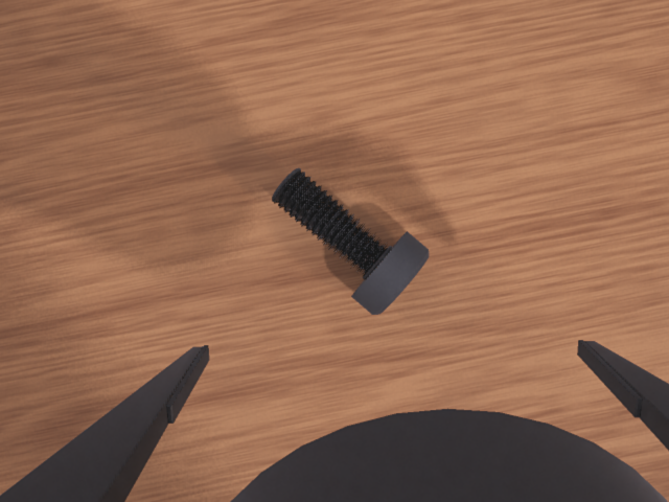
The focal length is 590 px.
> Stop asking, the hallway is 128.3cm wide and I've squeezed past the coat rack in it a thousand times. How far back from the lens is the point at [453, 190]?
approximately 22.3cm
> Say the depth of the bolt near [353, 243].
approximately 20.4cm
